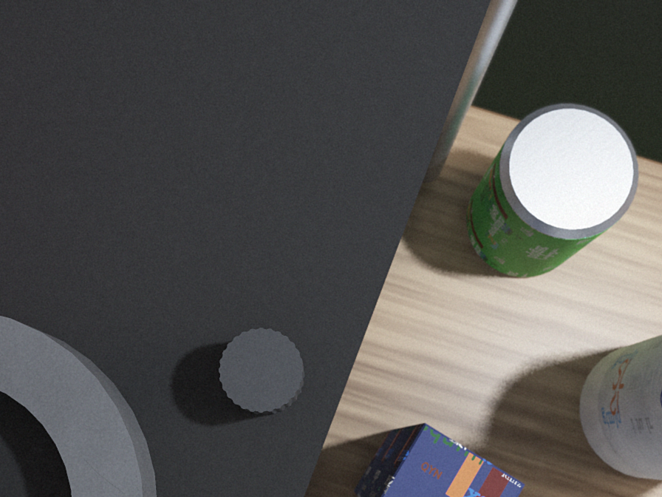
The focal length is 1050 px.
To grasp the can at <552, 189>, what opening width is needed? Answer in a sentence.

The can at <552, 189> measures 63 mm across.

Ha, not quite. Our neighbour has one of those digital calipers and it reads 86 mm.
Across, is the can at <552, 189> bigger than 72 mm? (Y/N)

Y

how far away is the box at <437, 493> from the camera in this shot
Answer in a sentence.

In camera coordinates, the box at <437, 493> has a depth of 531 mm.

